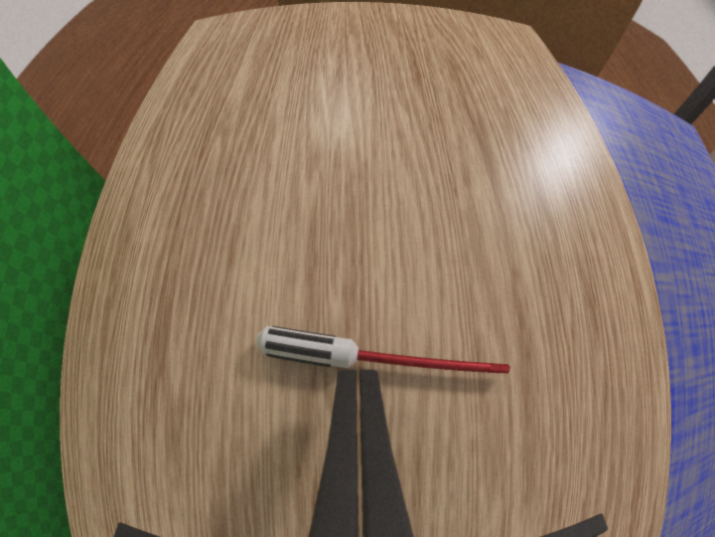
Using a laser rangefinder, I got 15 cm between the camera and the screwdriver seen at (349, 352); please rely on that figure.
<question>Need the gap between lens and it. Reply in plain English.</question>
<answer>No need to estimate: it's 15 cm.</answer>
